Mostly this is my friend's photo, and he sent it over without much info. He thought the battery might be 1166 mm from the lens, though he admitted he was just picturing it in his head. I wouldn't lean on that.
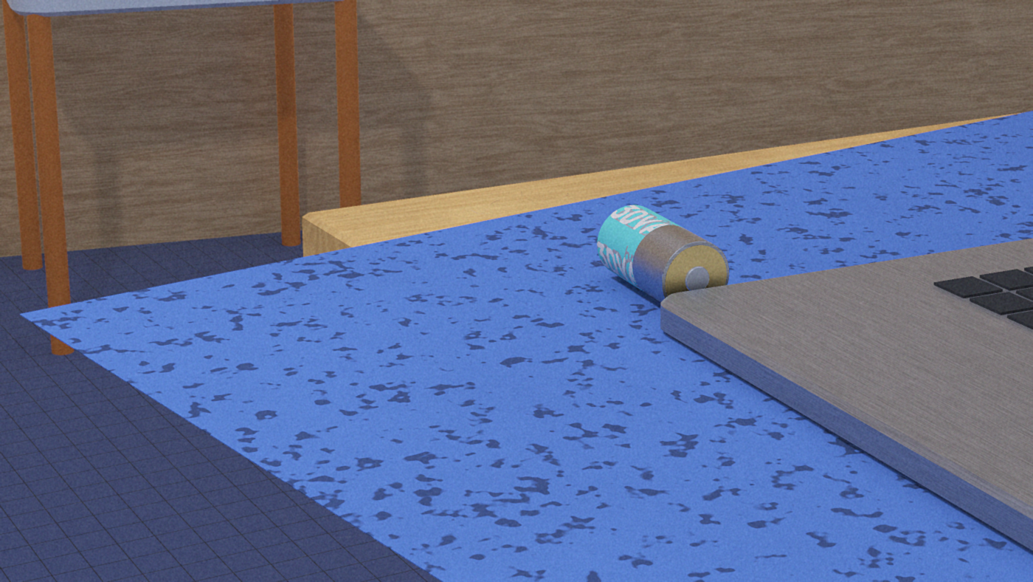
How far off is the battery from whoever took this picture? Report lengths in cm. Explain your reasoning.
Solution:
Physical size ≈ 2.6 cm
Edge pixels: (644, 292), (680, 226)
Apparent size = √((680 − 644)² + (292 − 226)²) = 75 px
Focal length ≈ 1990 px
Depth = focal length × physical size / apparent size = 1990 × 2.6 / 75 = 69.0 cm
